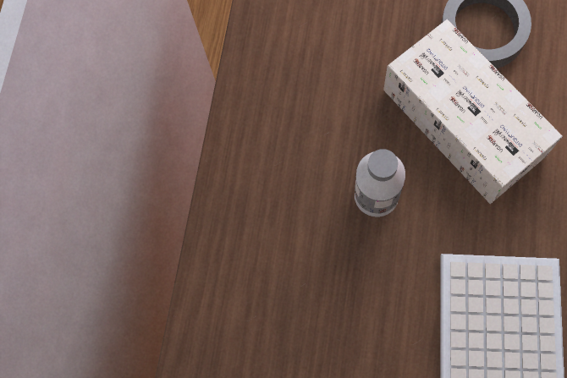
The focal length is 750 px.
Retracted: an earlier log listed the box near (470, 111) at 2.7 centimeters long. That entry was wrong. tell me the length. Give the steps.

Distance from the camera ≈ 82.1 cm
Endpoints: (411, 47), (527, 171)
Apparent size = √((527 − 411)² + (171 − 47)²) = 170 px
Actual size = distance from the camera × apparent size ÷ focal length = 82.1 × 170 ÷ 750 = 18.6 cm
